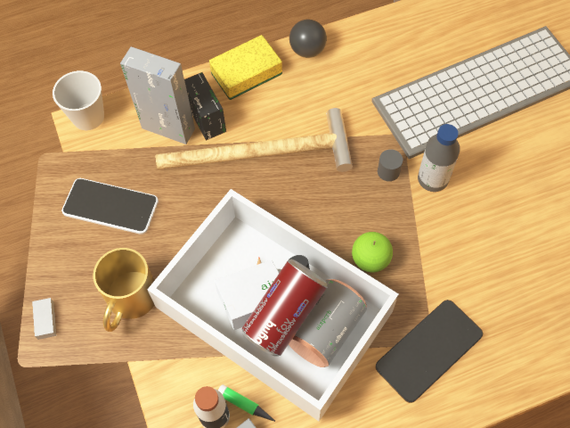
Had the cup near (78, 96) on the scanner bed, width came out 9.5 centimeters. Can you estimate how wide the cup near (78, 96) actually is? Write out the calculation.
True span = 9.5 cm, as given
There's nothing to calculate: the width is 9.5 cm.
